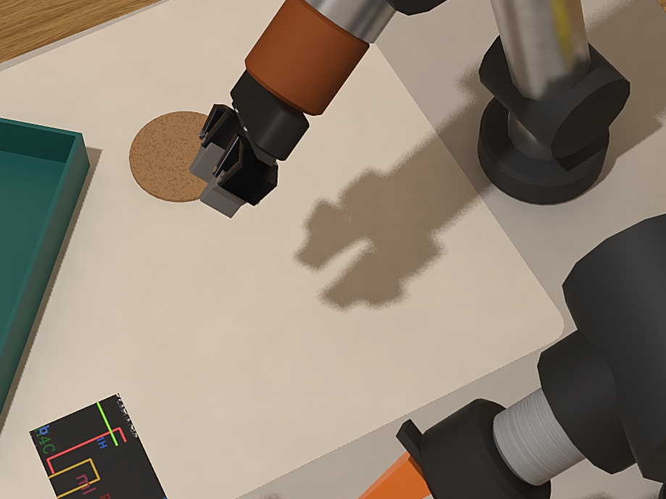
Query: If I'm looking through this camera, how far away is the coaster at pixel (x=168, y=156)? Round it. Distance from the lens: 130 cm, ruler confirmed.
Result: 130 cm
